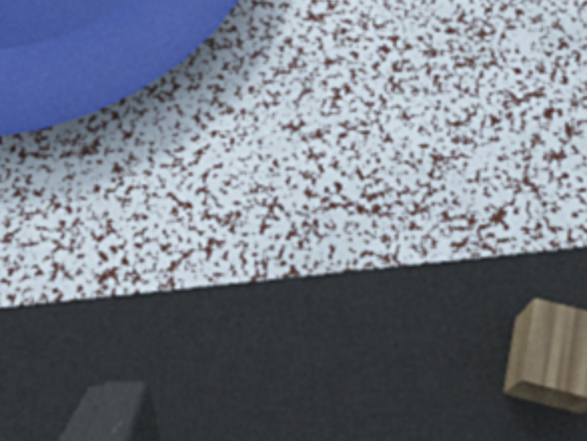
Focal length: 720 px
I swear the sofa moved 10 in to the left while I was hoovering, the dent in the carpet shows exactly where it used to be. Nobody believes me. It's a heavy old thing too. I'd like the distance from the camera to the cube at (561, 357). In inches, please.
About 9.2 in.

